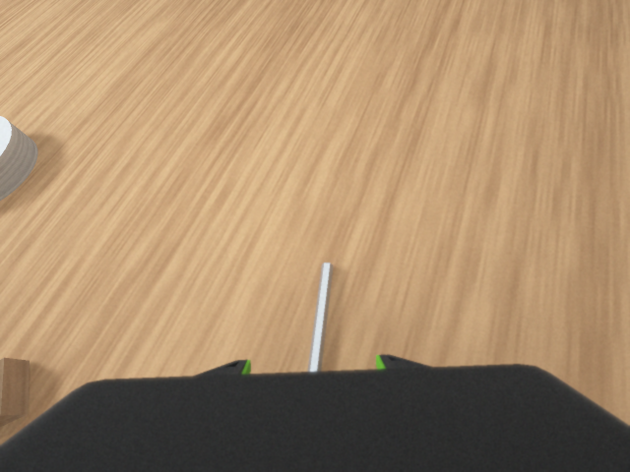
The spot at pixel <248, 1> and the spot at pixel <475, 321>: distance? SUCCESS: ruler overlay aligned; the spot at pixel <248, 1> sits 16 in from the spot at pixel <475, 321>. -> 16 in
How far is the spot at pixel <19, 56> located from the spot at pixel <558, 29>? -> 22.5 in
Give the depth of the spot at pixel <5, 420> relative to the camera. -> 6.9 in
